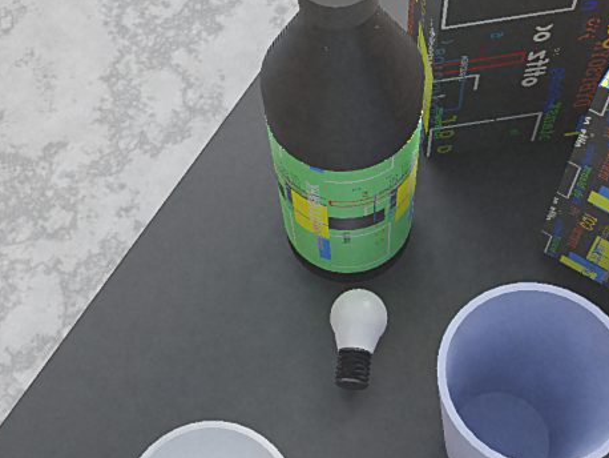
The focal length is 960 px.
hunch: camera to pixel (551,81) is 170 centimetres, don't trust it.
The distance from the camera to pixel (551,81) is 49 centimetres.
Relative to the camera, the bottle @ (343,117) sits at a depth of 37 centimetres.
